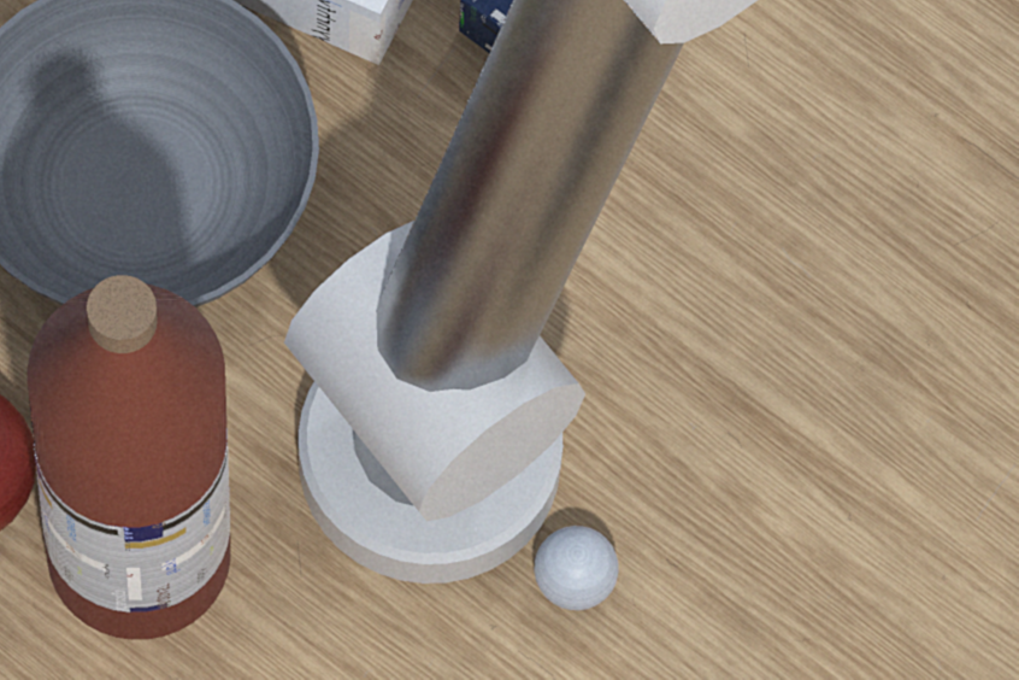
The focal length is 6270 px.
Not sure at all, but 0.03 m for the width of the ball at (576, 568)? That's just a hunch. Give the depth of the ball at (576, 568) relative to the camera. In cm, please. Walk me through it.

Real size ≈ 3.8 cm
Edges: (535, 567), (617, 567)
Size in the image = 617 - 535 = 82 px
Depth = focal length · real size / size in the image = 6270 · 3.8 / 82 = 290.6 cm
